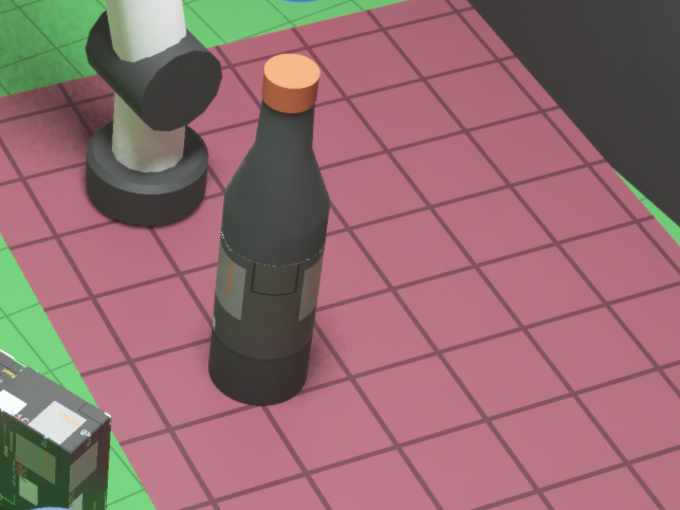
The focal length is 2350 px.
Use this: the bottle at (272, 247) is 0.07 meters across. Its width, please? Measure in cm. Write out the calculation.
Physical size ≈ 7.0 cm (as stated)
So the width is 7.0 cm.
